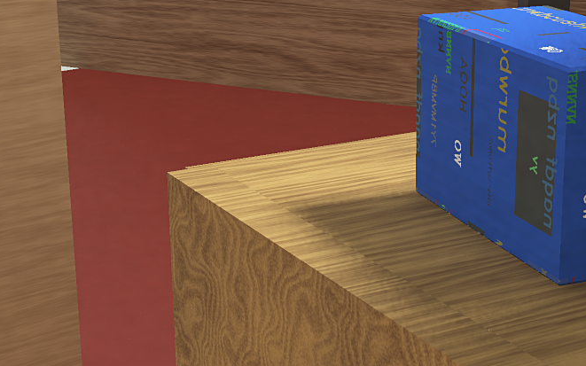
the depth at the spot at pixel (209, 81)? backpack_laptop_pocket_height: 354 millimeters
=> Approx. 5002 millimeters
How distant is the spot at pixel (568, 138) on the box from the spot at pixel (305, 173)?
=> Approx. 105 millimeters
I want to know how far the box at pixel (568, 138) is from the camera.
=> Approx. 246 millimeters
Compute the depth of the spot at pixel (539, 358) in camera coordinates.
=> Approx. 224 millimeters
